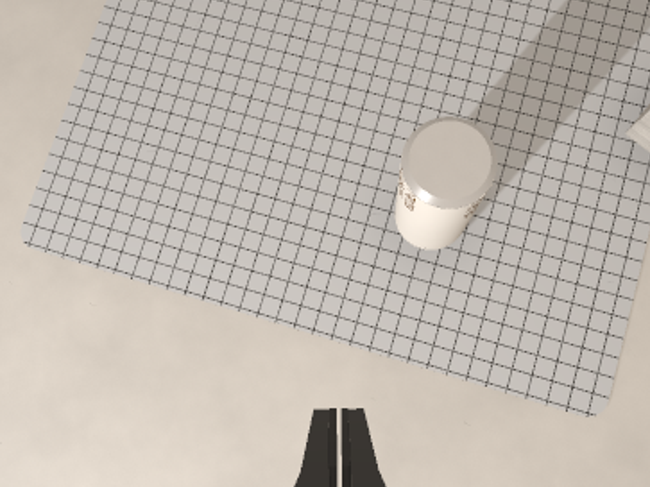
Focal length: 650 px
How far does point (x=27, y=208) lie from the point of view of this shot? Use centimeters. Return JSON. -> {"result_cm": 51.7}
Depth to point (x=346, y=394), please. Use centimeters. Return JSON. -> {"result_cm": 47}
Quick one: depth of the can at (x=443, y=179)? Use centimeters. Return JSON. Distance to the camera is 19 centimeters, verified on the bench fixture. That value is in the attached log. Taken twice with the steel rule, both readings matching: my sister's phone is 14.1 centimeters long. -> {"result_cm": 19}
